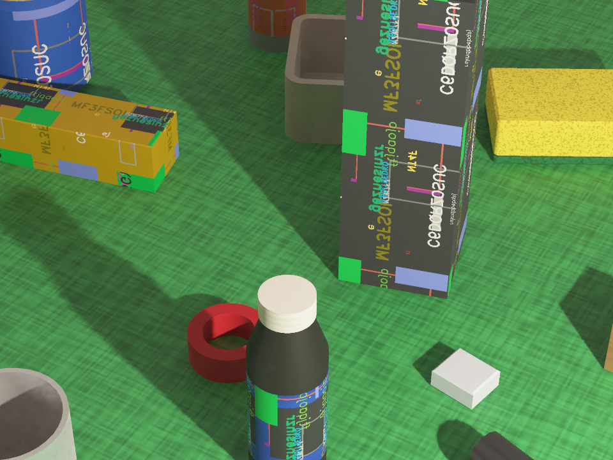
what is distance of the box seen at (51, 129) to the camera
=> About 971 mm
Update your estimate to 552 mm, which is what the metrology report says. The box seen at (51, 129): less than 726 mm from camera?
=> Yep
